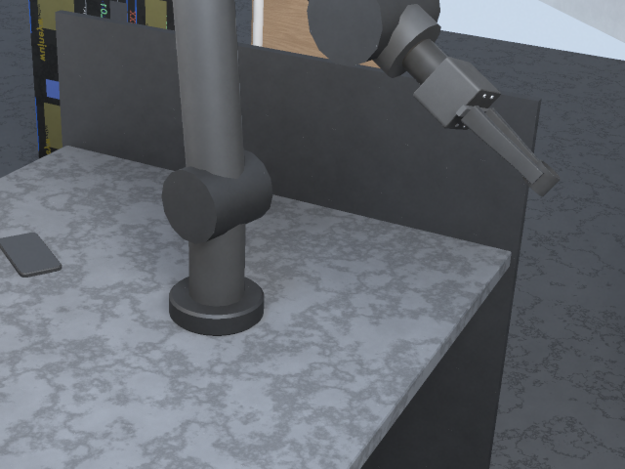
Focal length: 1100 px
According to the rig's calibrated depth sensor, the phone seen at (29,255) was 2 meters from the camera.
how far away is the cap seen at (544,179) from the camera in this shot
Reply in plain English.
The camera is 1.4 meters from the cap seen at (544,179).
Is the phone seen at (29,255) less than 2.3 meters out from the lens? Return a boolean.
True
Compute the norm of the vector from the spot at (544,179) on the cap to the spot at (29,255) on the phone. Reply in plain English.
It comes to 1 meter.
